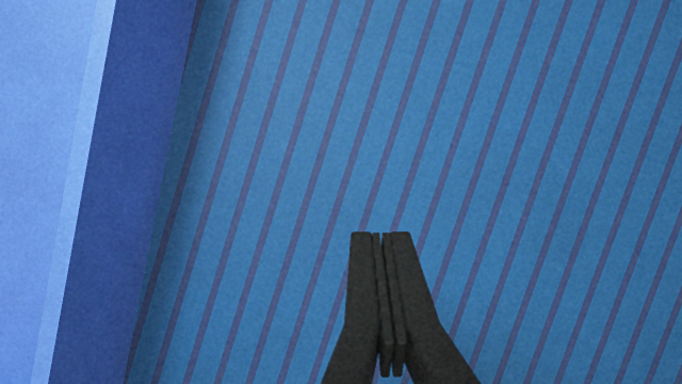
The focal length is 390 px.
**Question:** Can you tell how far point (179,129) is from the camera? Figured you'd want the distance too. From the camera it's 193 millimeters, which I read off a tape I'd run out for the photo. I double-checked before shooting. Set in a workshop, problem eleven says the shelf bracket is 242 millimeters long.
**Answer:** 193 millimeters

